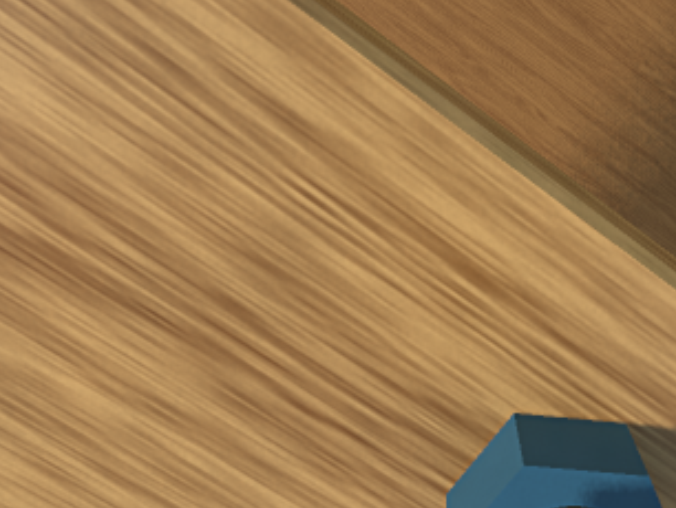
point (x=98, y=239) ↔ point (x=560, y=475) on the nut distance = 7.6 centimeters.
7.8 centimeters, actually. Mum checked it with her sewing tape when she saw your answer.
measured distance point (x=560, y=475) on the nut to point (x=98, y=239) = 7.8 centimeters.
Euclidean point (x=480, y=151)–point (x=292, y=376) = 4.7 centimeters.
